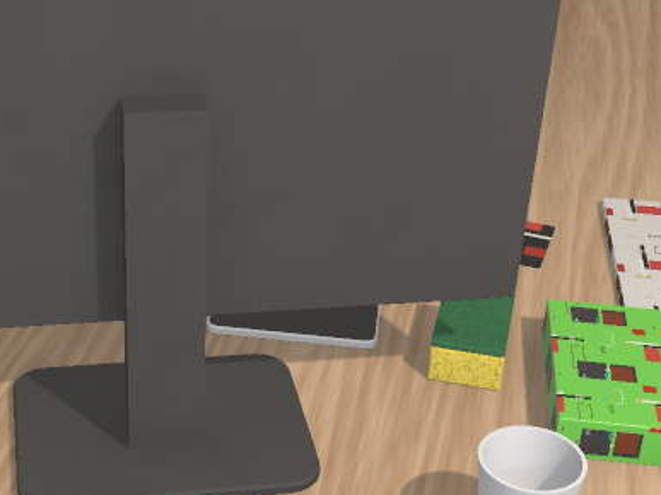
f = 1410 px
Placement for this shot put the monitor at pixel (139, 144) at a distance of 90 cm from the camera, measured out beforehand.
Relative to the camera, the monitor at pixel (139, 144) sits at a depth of 90 cm.
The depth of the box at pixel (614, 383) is 109 cm.
